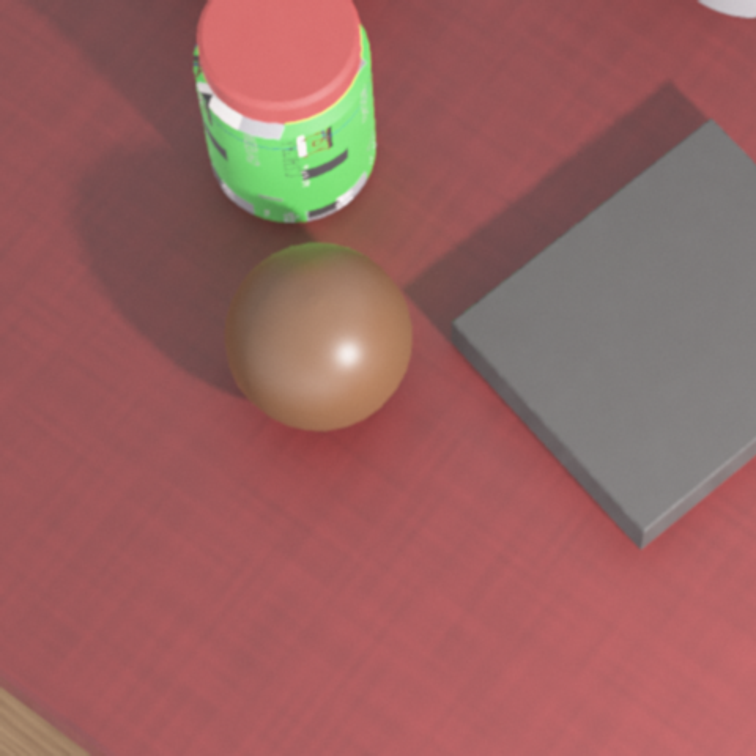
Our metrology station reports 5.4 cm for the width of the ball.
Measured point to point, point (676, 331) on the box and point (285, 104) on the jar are 13.9 cm apart.
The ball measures 5.4 cm across.
